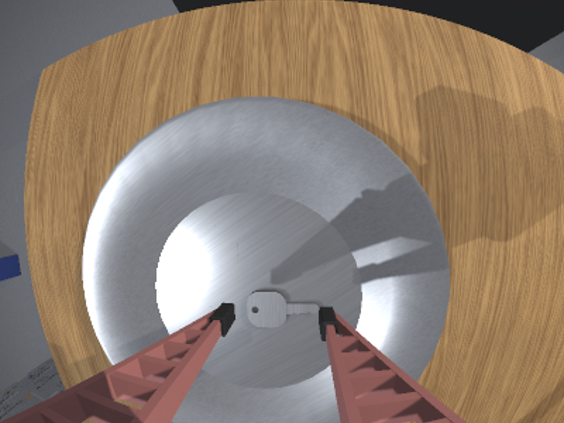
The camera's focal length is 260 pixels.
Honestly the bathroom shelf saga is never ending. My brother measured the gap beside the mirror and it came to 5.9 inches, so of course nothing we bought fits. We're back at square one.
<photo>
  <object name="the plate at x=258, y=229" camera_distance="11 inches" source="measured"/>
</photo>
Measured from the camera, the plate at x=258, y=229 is 11 inches away.
